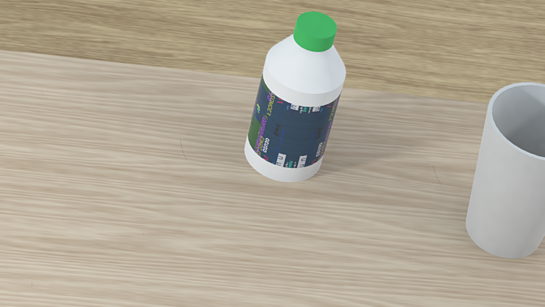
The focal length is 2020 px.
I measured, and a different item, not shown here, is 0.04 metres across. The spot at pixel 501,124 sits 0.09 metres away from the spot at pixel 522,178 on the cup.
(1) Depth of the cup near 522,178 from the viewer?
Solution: about 1.95 metres
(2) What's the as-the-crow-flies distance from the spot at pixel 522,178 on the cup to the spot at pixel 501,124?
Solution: 0.09 metres
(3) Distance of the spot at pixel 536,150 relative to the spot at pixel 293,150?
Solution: about 0.25 metres
